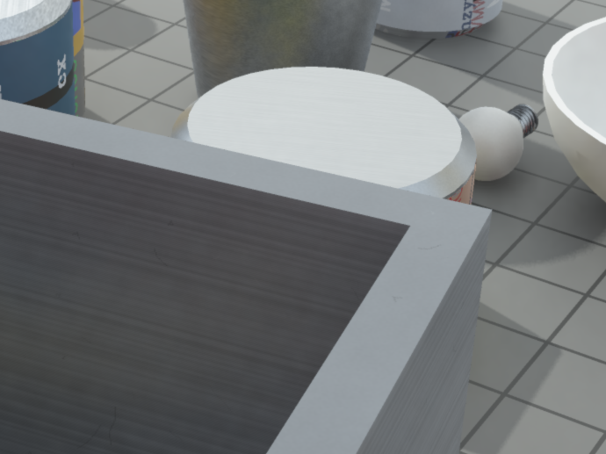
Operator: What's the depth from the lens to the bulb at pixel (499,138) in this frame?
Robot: Roughly 0.585m from the viewpoint.
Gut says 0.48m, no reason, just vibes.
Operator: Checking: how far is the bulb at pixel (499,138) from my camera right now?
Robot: 0.585m, roughly.
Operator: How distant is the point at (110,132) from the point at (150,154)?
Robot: Somewhere around 0.014m.
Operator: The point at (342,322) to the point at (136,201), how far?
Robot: They're about 0.053m apart.
